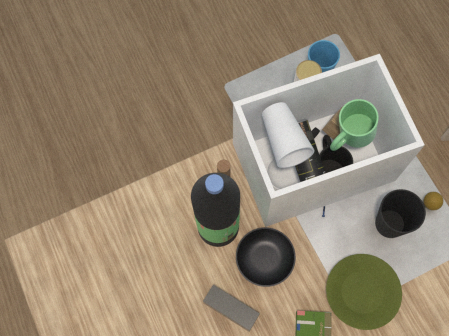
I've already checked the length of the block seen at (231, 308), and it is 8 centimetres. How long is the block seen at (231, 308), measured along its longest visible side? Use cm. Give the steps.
True span = 8.0 cm (from the question)
No estimate is needed, so the answer is 8.0 cm.
